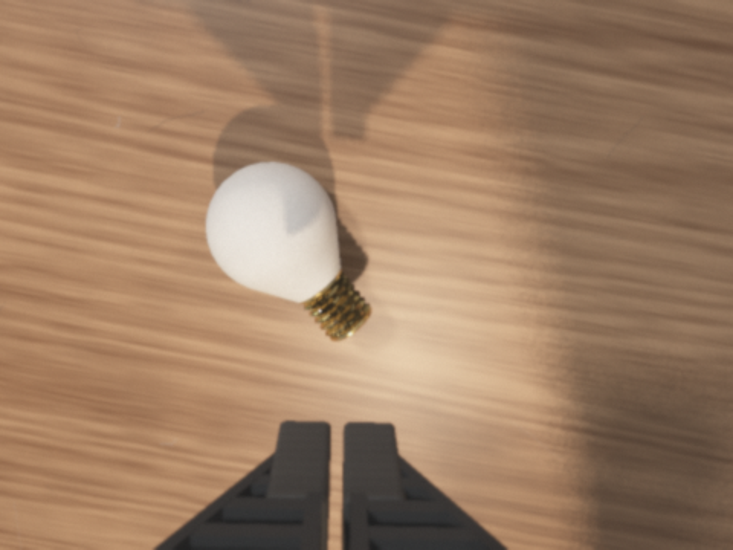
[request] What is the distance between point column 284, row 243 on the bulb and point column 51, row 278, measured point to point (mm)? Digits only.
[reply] 98
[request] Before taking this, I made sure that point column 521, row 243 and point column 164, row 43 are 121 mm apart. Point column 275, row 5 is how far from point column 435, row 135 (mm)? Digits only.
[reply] 58
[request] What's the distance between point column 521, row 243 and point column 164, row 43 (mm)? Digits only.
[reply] 121
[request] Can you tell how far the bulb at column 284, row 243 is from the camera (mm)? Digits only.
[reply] 151
